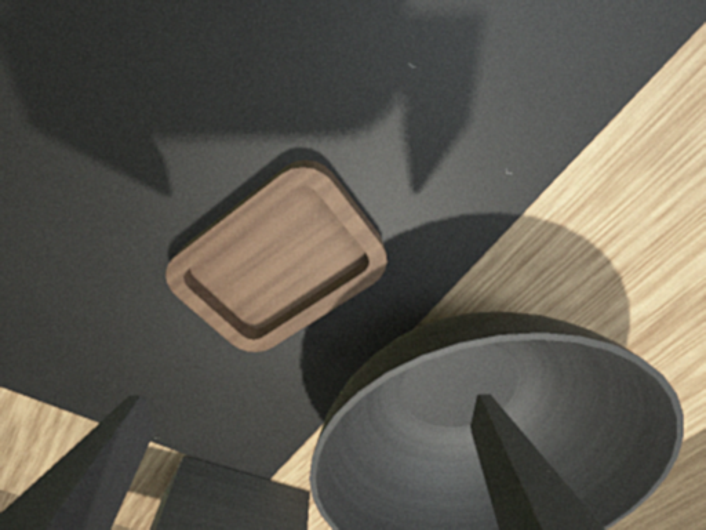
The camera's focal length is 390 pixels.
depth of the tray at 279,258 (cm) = 19.2
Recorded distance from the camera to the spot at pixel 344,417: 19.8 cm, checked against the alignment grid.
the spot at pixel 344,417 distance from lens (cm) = 19.8
